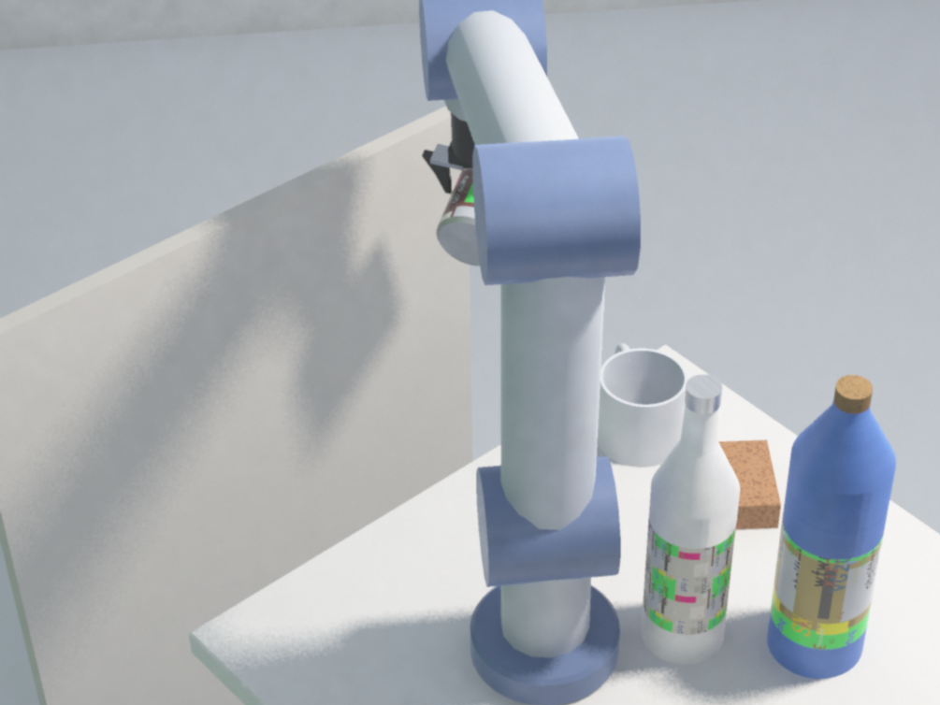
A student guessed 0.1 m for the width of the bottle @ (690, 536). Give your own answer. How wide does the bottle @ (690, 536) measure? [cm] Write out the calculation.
Distance from the camera ≈ 169.1 cm
Opposite edges: (649, 514), (735, 523)
Apparent size = √((735 − 649)² + (523 − 514)²) = 86 px
Focal length ≈ 1990 px
True size = distance from the camera × apparent size / focal length = 169.1 × 86 / 1990 = 7.3 cm
